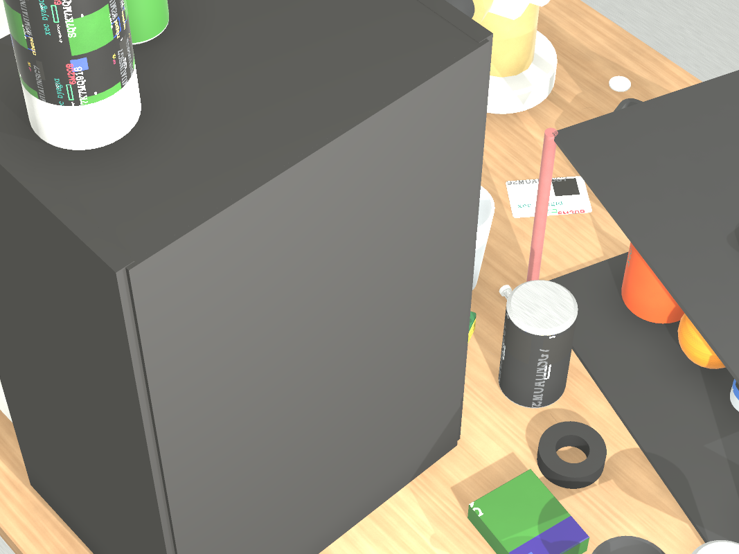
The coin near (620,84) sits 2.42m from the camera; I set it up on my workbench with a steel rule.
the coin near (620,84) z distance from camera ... 2.42m
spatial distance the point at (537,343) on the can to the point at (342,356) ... 0.36m
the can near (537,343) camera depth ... 1.92m
